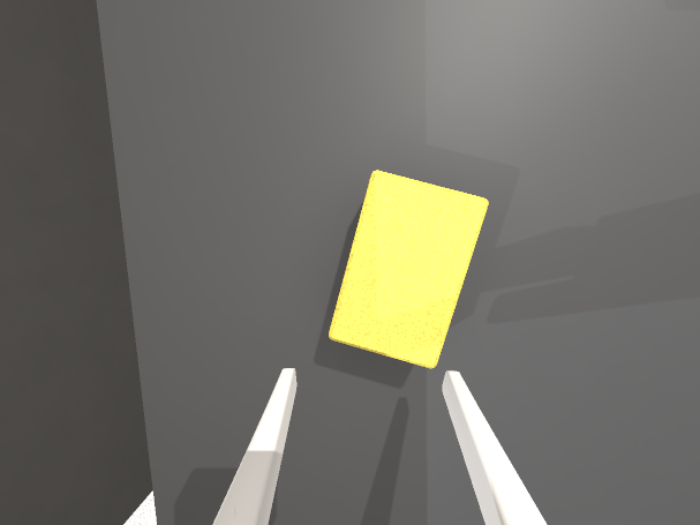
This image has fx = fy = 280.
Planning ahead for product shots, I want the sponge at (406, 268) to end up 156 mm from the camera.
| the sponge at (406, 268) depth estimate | 131 mm |
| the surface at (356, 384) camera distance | 172 mm |
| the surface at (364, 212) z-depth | 130 mm |
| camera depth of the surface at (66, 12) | 463 mm |
